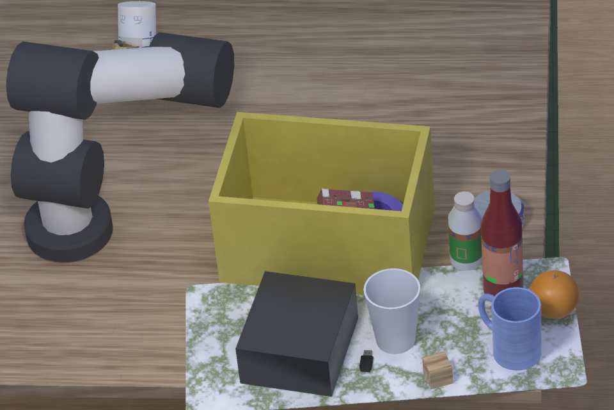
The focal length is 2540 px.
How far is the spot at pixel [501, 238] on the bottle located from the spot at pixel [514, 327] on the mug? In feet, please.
Around 0.5ft.

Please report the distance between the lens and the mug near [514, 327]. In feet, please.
Around 11.9ft.

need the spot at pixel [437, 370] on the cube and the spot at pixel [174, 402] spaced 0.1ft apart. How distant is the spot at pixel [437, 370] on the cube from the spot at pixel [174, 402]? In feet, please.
Around 3.5ft.

